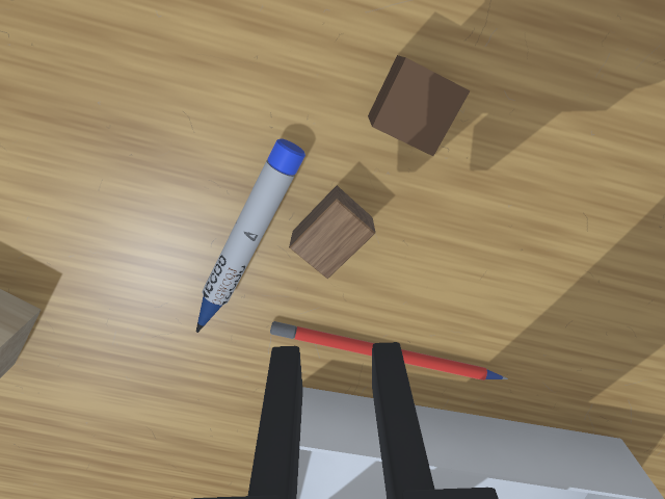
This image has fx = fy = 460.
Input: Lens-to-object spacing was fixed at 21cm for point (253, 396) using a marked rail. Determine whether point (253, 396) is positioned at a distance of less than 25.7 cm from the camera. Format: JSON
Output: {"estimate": true}
